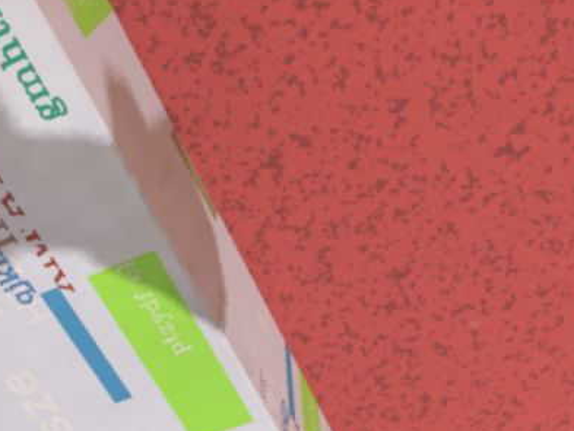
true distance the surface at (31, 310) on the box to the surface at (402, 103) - 102 mm
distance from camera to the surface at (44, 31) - 119 mm
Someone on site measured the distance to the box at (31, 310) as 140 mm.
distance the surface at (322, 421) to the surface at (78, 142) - 125 mm
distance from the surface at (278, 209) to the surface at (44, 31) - 84 mm
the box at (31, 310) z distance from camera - 140 mm
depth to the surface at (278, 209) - 183 mm
